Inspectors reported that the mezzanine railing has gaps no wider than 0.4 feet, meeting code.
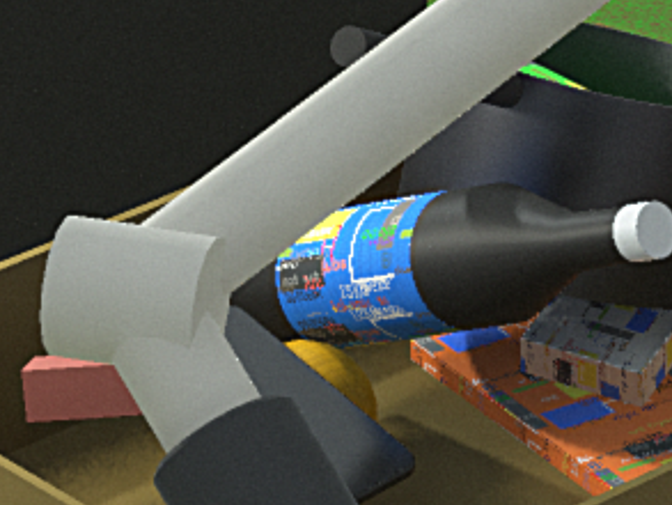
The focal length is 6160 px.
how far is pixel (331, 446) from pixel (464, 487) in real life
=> That's roughly 0.4 feet.
